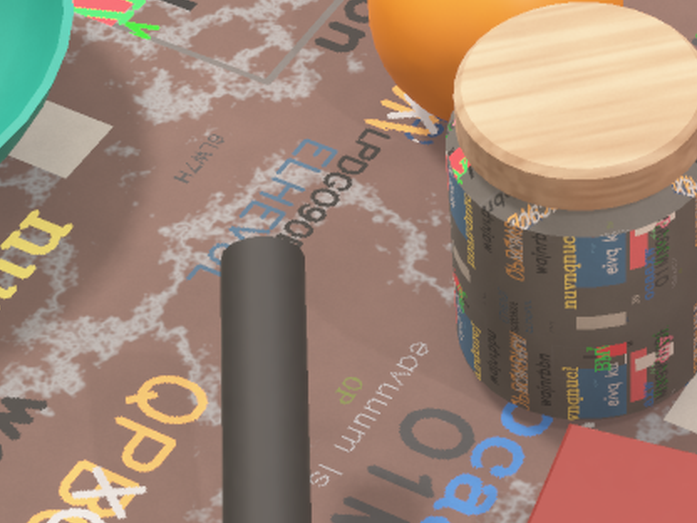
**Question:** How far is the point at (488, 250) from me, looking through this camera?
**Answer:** approx. 826 mm

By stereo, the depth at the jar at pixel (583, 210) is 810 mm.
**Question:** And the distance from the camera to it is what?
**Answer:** 810 mm

